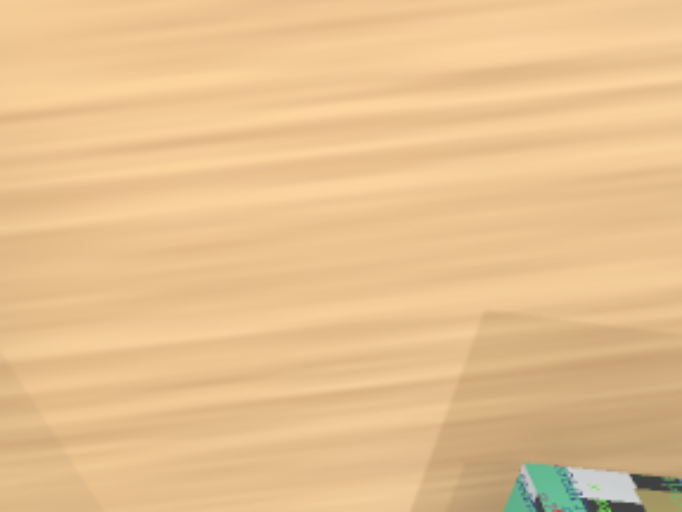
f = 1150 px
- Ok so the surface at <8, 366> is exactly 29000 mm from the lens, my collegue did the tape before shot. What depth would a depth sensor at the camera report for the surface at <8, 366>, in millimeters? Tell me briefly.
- That 29000 mm doesn't fit this picture. I'd estimate 245 mm.
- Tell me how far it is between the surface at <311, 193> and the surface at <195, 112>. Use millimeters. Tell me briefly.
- Roughly 30 mm in a straight line.
